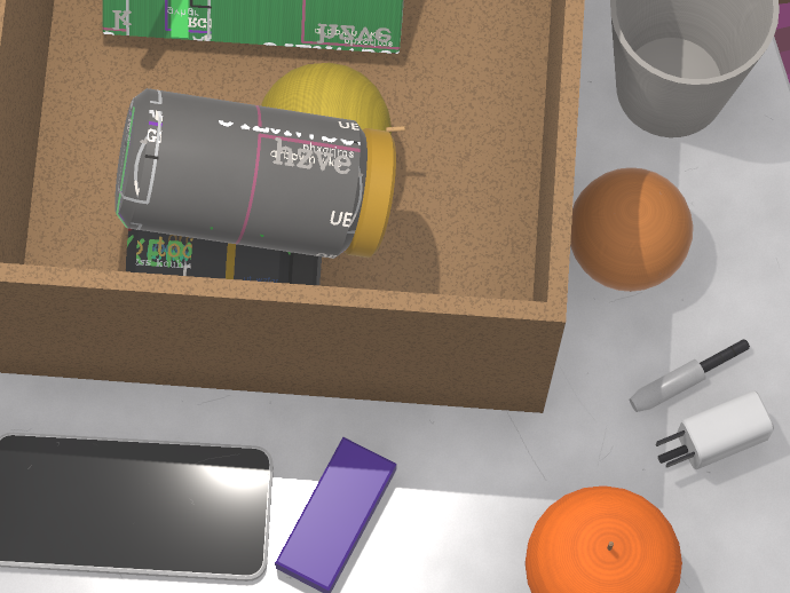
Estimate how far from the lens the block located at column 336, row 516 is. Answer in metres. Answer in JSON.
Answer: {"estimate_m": 1.5}
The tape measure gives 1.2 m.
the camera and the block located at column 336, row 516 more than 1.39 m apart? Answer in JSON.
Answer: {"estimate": false}
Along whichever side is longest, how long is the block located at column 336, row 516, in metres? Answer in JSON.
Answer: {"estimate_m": 0.06}
